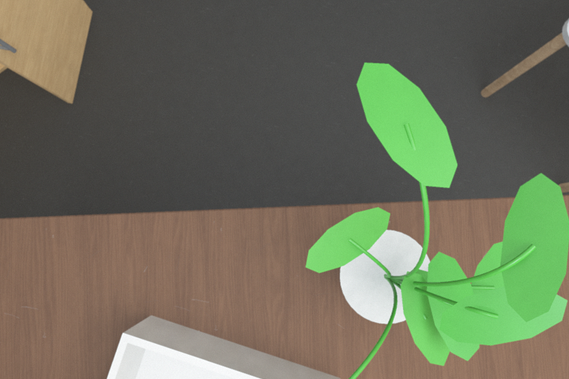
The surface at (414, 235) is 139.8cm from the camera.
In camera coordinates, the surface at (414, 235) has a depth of 139.8cm.
